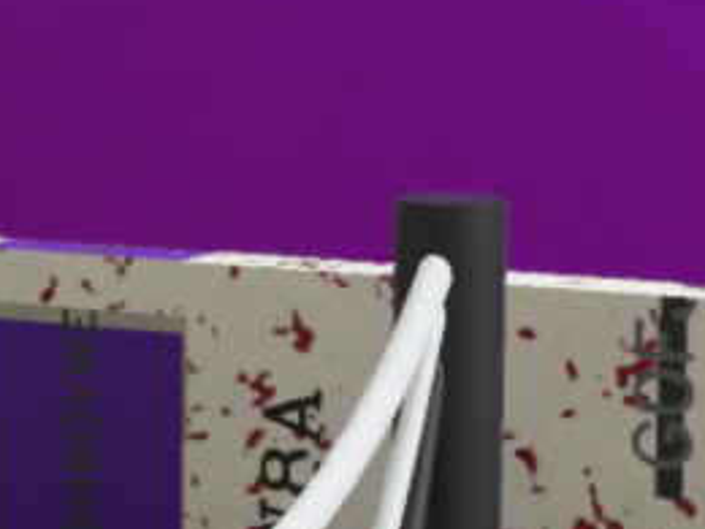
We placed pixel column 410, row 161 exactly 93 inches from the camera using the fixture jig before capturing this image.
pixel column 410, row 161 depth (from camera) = 93 inches.
